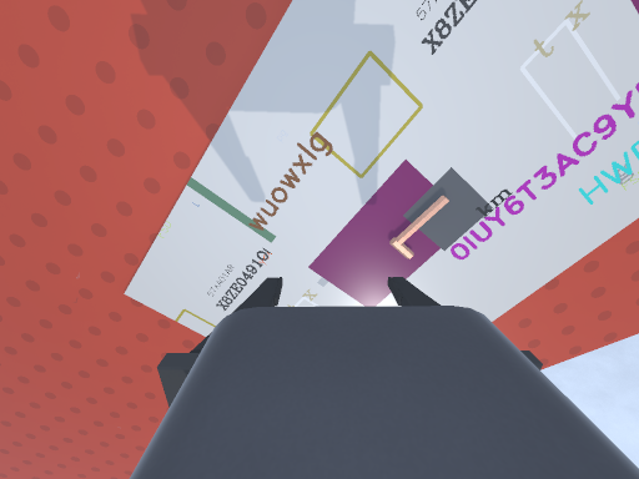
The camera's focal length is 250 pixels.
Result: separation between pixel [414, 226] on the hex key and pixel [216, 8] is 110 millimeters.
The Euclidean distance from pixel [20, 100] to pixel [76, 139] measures 21 millimeters.
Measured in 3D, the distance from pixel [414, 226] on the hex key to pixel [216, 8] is 110 millimeters.
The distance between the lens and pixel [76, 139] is 101 millimeters.
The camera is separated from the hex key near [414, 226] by 111 millimeters.
